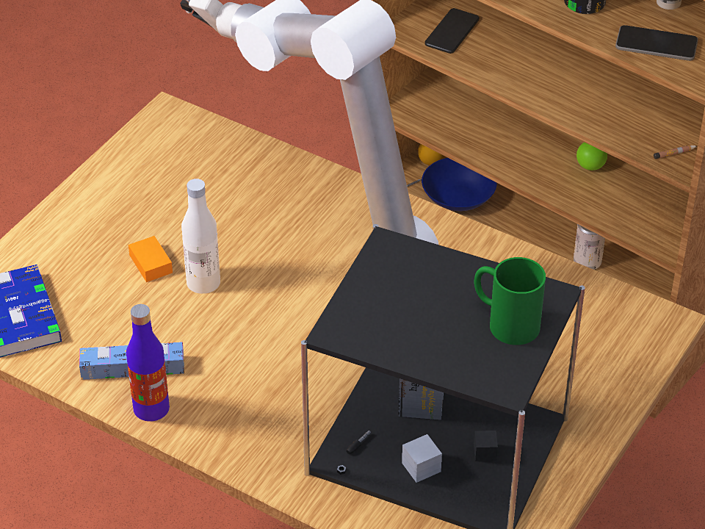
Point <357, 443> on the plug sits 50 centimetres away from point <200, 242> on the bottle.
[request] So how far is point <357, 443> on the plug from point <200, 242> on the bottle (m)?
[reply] According to the information above, 0.5 metres.
